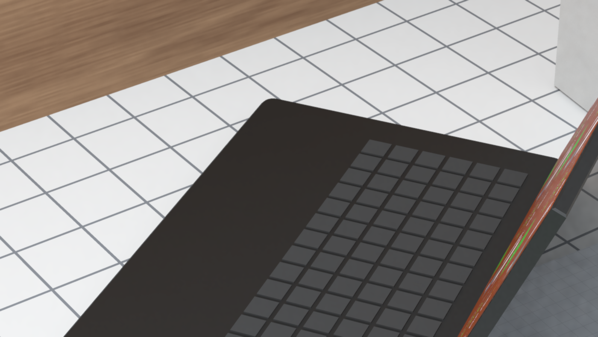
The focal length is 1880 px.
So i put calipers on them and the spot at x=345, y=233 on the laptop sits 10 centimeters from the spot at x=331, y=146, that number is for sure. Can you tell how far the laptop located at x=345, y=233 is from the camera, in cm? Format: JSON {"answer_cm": 113}
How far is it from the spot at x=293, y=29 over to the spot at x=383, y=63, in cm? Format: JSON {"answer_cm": 8}
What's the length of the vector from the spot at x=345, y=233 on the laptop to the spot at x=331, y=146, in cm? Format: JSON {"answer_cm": 10}
